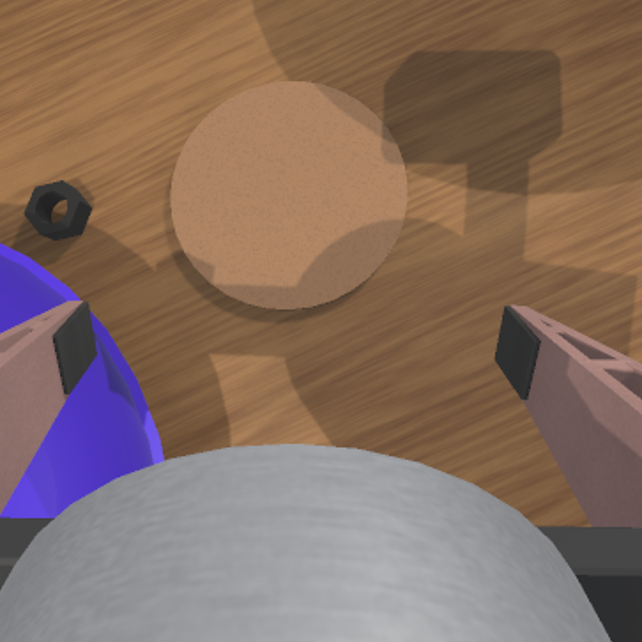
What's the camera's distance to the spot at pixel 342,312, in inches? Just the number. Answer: 6.9
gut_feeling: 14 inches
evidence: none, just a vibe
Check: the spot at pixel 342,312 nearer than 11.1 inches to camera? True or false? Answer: true
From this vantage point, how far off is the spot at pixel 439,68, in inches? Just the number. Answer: 7.1
